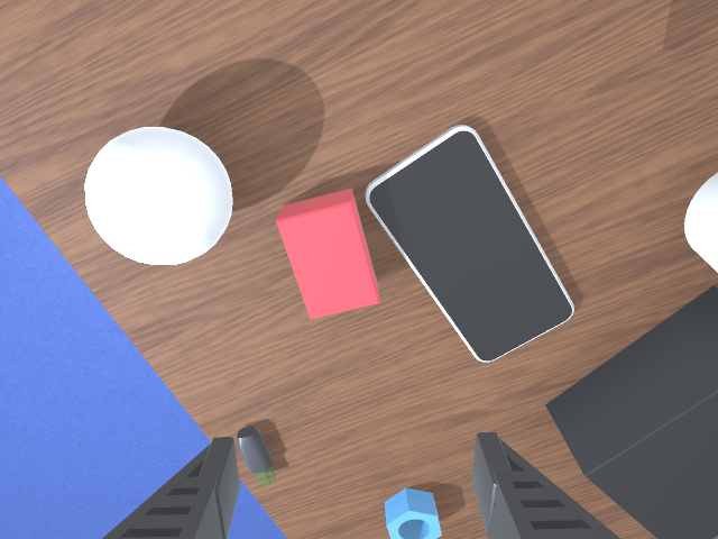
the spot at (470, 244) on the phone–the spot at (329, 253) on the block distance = 83 mm
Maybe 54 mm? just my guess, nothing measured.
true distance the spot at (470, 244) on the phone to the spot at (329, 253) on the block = 83 mm
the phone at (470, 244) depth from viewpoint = 279 mm
